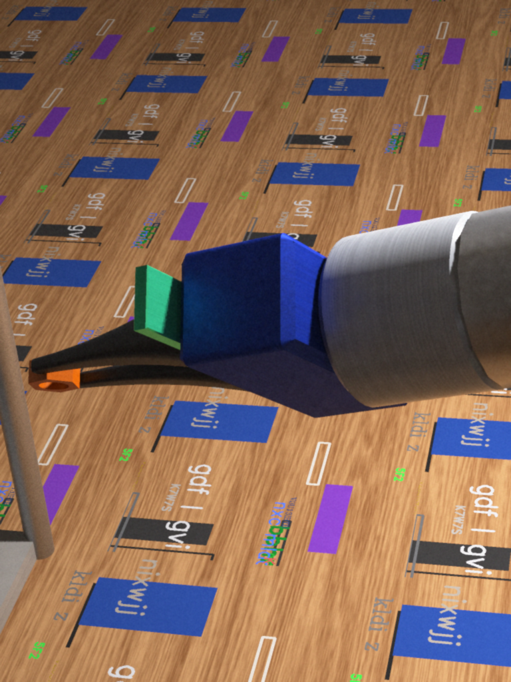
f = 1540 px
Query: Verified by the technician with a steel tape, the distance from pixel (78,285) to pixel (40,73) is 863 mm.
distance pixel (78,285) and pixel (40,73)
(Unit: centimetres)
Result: 86.3 cm.
